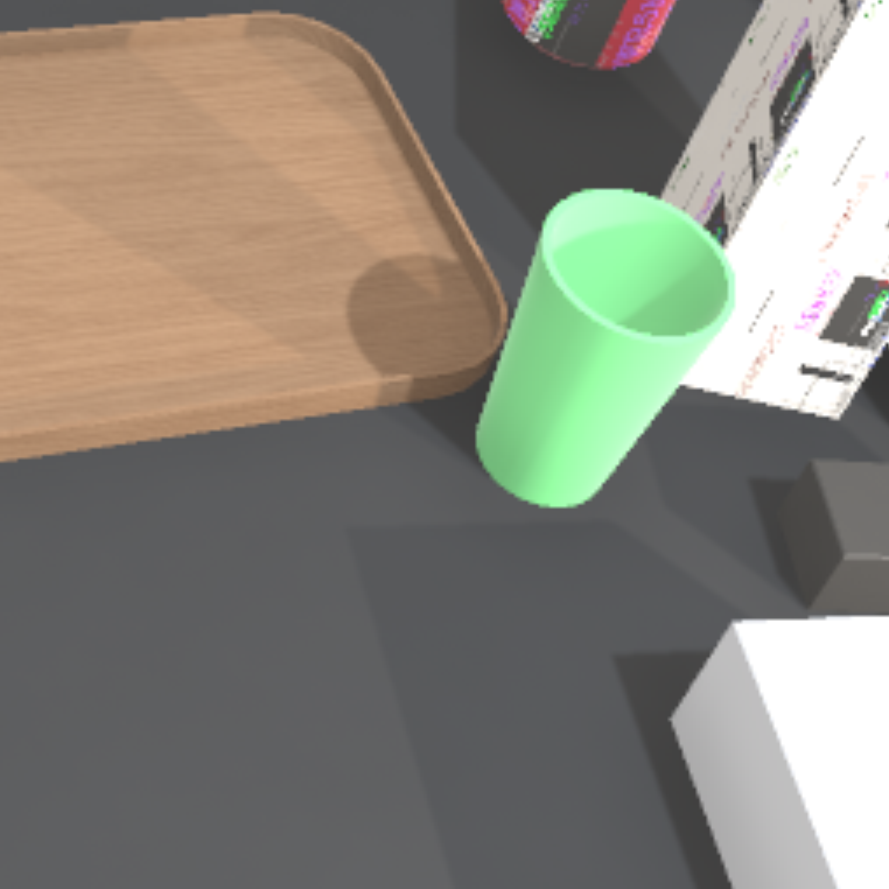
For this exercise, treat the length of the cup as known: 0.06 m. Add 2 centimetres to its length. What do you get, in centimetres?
8

